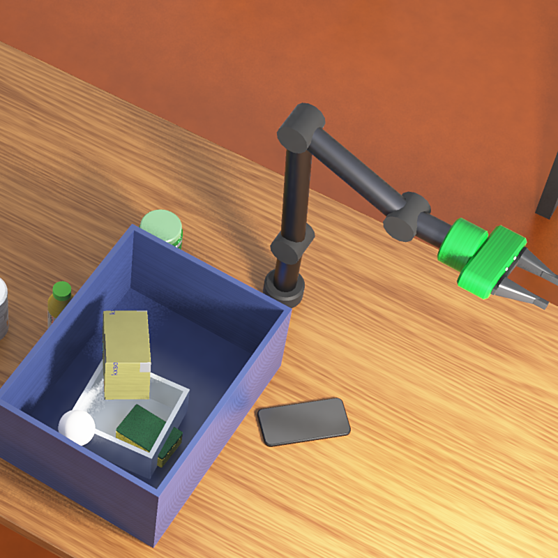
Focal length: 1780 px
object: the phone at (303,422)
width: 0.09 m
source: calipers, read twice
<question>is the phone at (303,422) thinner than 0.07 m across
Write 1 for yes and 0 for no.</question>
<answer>0</answer>
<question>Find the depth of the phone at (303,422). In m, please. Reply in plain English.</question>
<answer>It's 3.95 m away.</answer>
